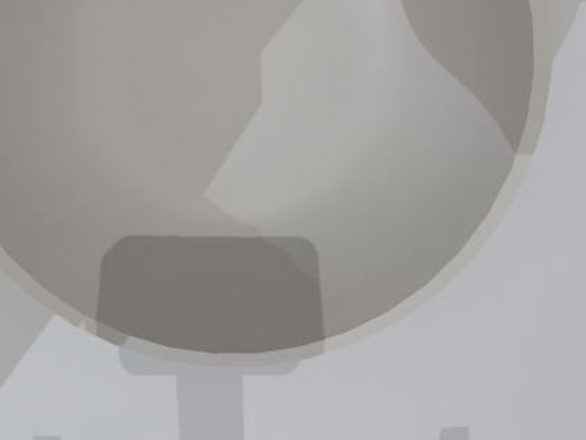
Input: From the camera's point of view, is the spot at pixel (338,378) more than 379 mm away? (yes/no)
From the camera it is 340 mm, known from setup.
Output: no
